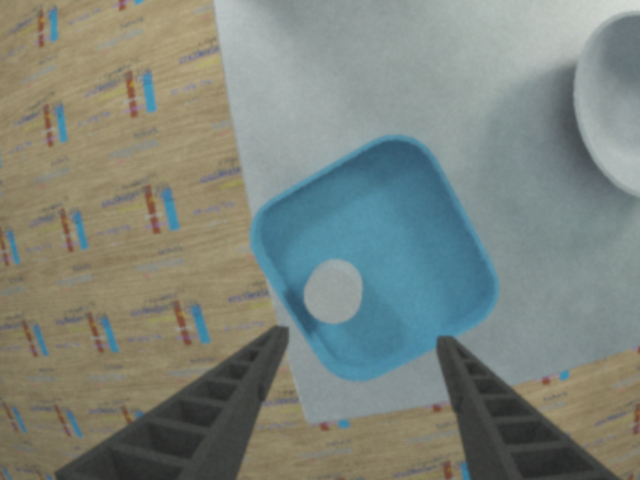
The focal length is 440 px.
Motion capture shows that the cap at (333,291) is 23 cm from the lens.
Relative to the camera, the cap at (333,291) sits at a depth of 23 cm.
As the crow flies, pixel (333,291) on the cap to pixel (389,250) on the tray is 4.1 cm.
